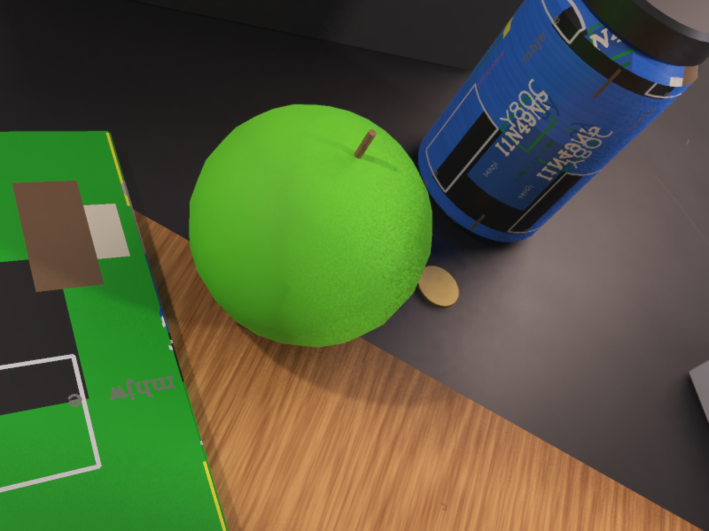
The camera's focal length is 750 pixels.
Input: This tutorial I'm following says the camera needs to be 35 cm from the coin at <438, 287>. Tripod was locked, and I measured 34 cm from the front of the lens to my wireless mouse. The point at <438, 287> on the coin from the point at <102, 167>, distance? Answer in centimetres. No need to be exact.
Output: About 14 cm apart.
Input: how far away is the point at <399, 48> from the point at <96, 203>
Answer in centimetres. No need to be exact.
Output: About 19 cm, straight-line.
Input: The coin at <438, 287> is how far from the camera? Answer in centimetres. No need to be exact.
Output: Around 31 cm.
